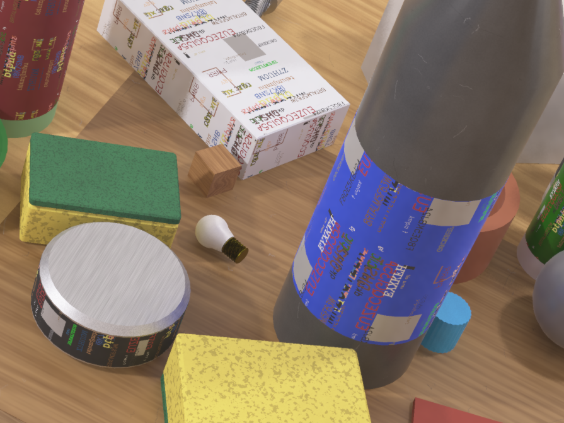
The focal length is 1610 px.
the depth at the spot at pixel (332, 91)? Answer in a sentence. The distance from the camera to the spot at pixel (332, 91) is 105.7 cm.
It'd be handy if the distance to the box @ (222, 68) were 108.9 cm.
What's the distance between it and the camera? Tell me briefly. The camera depth at the box @ (222, 68) is 104 cm.
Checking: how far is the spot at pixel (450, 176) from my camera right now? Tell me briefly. The spot at pixel (450, 176) sits 81.3 cm from the camera.
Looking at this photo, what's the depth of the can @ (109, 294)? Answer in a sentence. Seen from the camera, the can @ (109, 294) lies at a depth of 87.6 cm.
